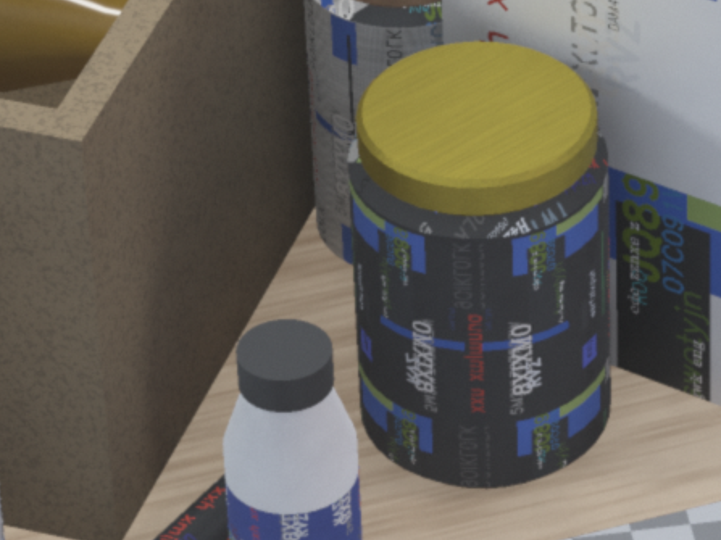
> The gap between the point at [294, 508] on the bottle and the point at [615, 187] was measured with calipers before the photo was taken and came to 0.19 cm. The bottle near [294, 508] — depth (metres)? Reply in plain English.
1.63 m from the camera.
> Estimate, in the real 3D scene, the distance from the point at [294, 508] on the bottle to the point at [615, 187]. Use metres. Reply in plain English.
It looks closer to 0.19 m, so I'd double-check that 0.19 cm.
